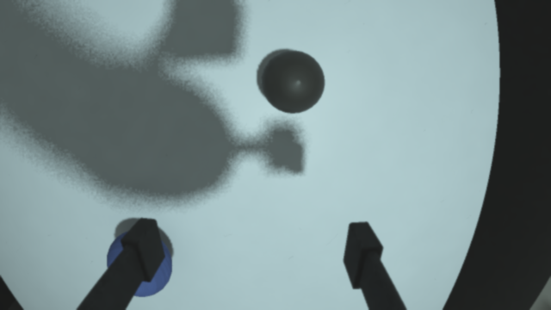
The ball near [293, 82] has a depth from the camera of 134 mm.
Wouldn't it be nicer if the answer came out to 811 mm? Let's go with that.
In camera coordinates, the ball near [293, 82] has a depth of 134 mm.
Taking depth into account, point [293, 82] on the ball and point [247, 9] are 70 mm apart.
